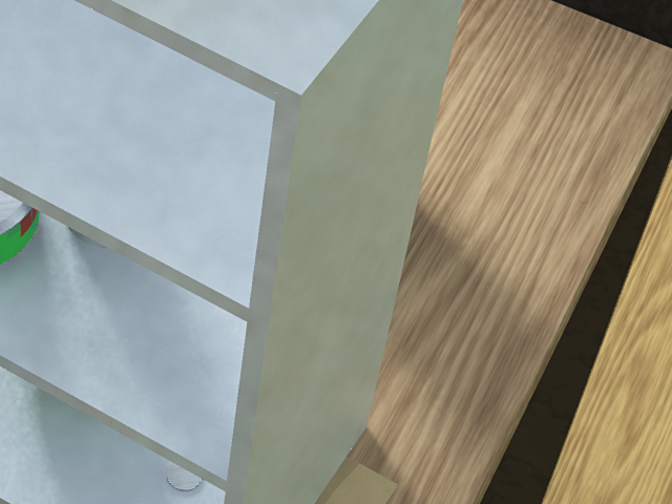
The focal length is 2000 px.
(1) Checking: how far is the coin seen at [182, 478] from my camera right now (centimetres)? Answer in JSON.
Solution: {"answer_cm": 118.2}
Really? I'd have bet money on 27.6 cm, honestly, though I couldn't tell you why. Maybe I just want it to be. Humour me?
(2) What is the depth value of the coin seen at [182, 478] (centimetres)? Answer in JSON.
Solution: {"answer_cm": 118.2}
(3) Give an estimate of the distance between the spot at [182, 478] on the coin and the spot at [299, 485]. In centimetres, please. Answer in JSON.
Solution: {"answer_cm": 8.7}
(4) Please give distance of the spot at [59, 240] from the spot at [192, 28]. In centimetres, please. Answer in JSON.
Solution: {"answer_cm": 32.8}
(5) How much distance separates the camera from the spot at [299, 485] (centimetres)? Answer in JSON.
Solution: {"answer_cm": 113}
